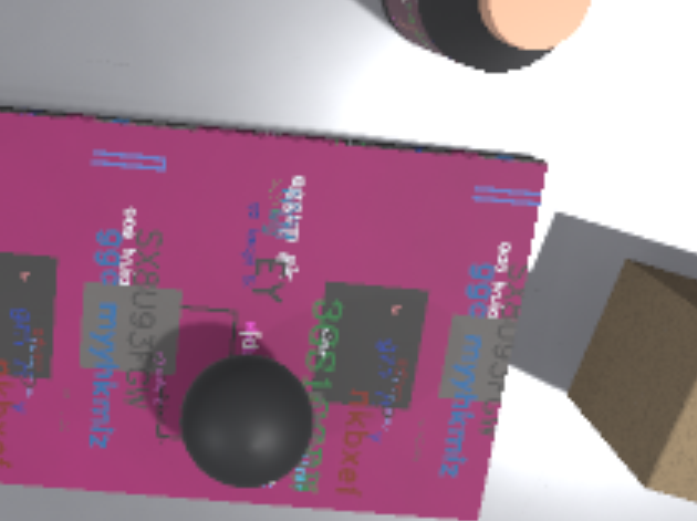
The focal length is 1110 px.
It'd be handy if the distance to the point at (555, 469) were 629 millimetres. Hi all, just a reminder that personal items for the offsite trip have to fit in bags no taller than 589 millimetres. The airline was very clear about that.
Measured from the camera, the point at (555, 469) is 537 millimetres away.
